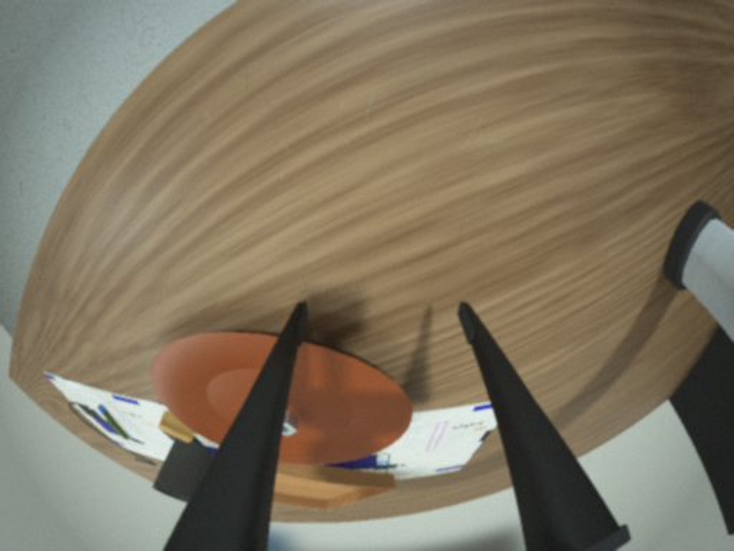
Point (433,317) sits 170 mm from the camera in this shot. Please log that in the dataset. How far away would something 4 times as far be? 680 mm.
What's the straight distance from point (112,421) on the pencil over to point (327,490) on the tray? 364 mm.
